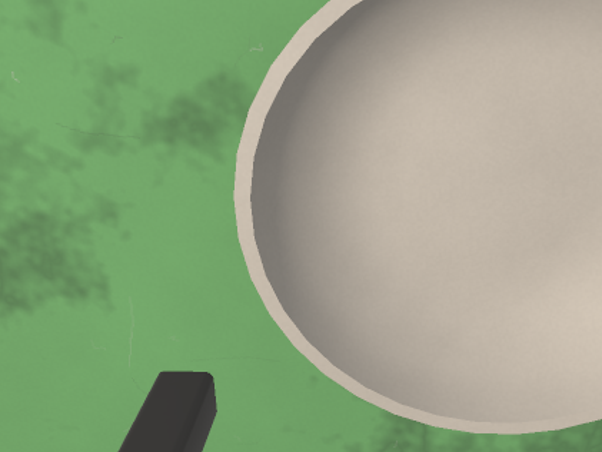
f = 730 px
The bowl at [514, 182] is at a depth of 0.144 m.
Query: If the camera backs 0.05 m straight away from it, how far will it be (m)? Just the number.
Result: 0.194
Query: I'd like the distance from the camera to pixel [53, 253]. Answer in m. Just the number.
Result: 0.176
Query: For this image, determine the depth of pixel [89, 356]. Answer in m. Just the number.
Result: 0.189
